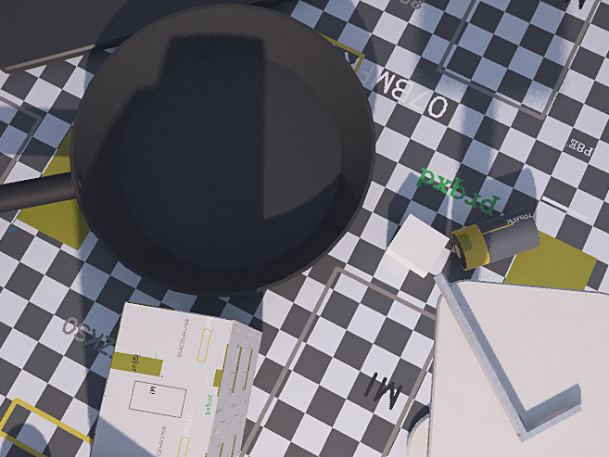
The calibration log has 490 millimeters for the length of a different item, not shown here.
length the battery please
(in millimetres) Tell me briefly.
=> About 65 millimeters, I think.
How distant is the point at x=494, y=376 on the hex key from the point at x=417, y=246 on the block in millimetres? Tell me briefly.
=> About 249 millimeters.
